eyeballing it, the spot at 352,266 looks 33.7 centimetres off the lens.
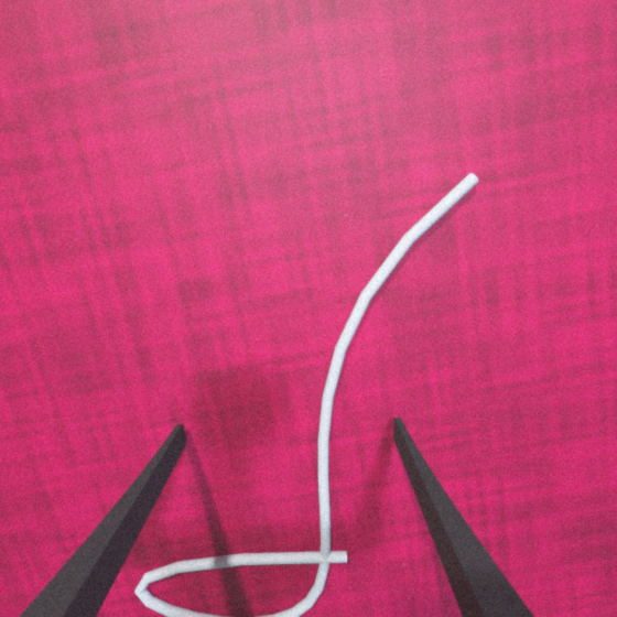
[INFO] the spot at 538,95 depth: 12.9 centimetres
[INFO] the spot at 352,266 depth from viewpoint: 14 centimetres
